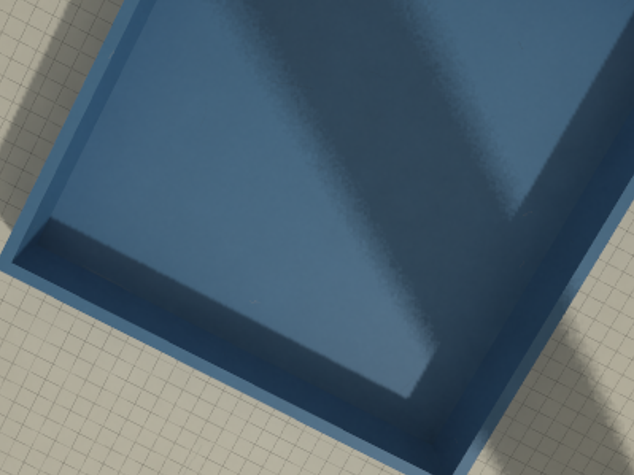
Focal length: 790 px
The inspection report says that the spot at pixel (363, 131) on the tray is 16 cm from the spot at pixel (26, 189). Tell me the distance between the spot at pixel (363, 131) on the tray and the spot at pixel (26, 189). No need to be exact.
16 cm.

